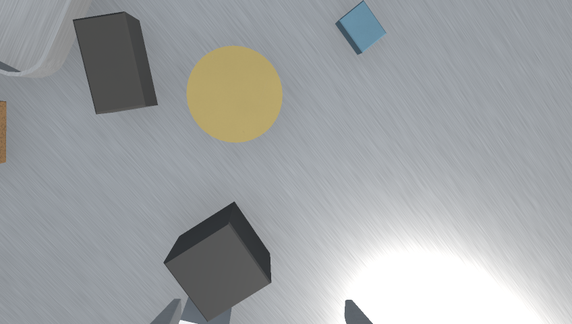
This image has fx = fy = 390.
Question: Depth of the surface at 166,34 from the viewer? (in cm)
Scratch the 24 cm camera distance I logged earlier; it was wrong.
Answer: around 28.4 cm

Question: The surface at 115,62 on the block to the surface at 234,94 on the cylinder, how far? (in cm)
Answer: around 8.6 cm

